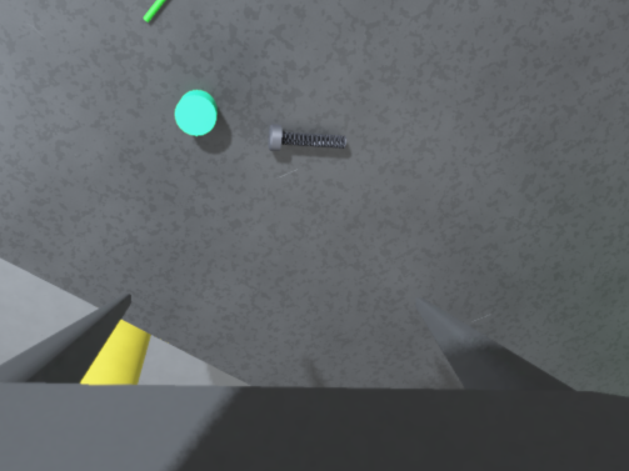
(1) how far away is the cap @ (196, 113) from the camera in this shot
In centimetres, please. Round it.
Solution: 26
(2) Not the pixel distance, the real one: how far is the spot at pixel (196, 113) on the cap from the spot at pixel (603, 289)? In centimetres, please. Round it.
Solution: 41
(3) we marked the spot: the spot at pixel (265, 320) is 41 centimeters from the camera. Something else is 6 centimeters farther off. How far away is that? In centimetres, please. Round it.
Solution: 47
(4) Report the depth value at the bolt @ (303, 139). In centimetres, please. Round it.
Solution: 31
